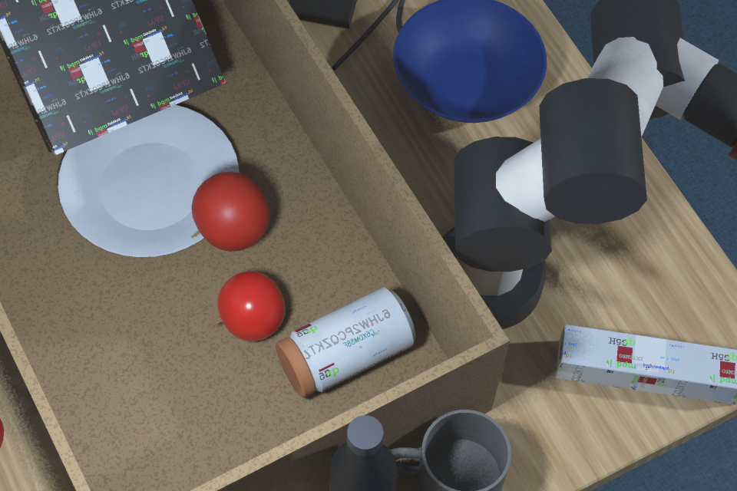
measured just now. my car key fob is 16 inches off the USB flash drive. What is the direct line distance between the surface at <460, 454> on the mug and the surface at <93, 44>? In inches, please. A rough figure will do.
22 inches
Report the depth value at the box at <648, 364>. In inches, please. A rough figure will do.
56 inches
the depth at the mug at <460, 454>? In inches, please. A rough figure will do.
55 inches
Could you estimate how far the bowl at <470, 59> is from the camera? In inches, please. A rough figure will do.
64 inches
